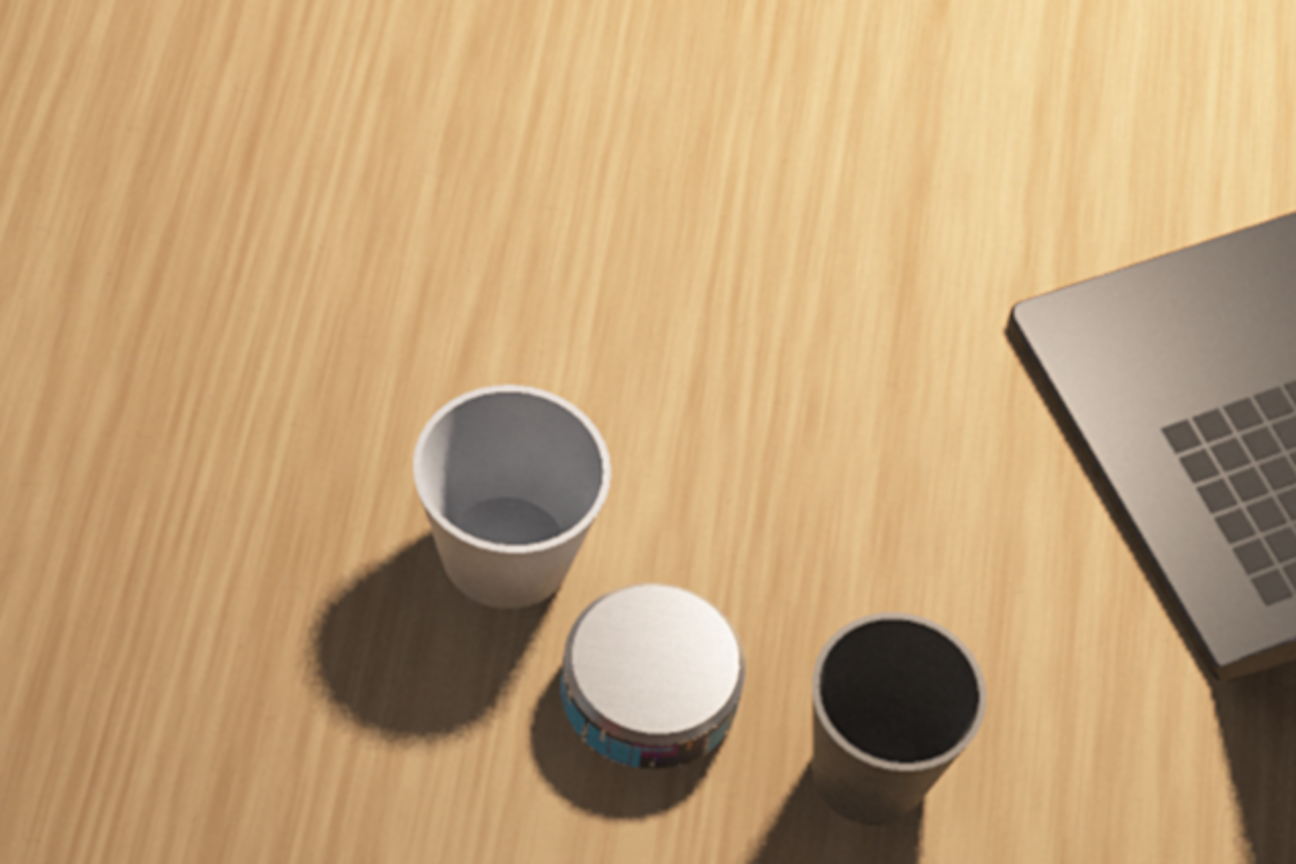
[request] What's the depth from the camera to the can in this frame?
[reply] 1.24 m.
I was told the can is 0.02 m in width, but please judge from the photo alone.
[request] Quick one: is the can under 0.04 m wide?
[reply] No.
